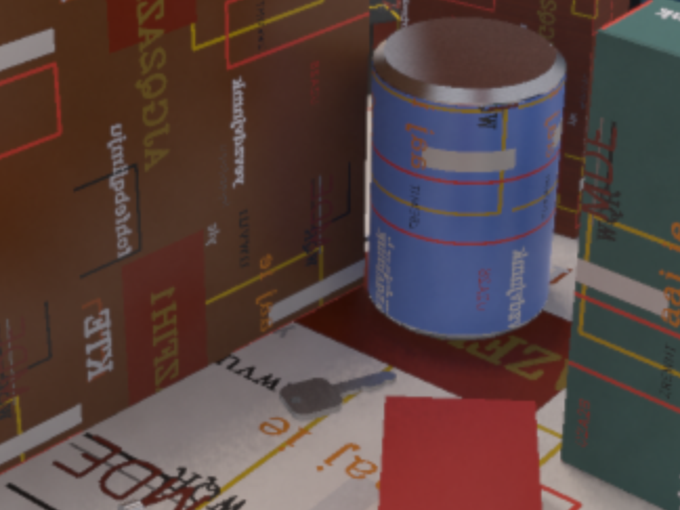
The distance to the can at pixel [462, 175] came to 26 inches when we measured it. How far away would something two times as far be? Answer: That would be 52 inches.
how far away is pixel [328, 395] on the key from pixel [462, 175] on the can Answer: Going straight from pixel [462, 175] on the can to pixel [328, 395] on the key covers 3.7 inches.
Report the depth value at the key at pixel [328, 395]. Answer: The key at pixel [328, 395] has a depth from the camera of 26.2 inches.
